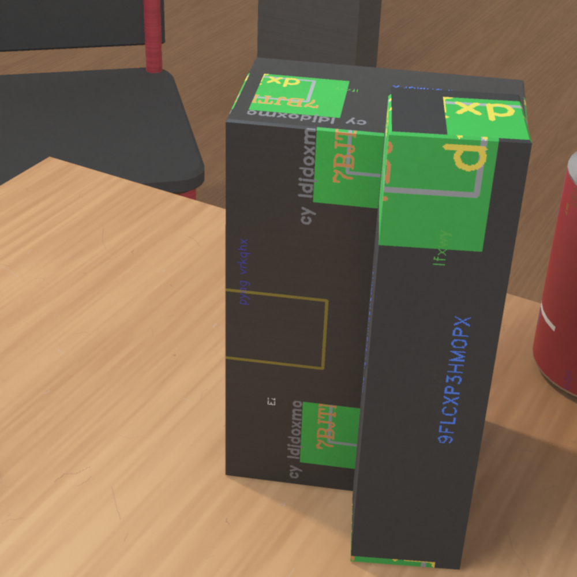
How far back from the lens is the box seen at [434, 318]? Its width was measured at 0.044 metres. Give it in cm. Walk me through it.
True span = 4.4 cm (from the question)
Edges: (367, 322), (499, 333)
Apparent span = sqrt((499 - 367)^2 + (333 - 322)^2) = 132 px
Focal length: about 1090 px
Distance from the camera = focal length * true span / apparent span = 1090 * 4.4 / 132 = 36.3 cm
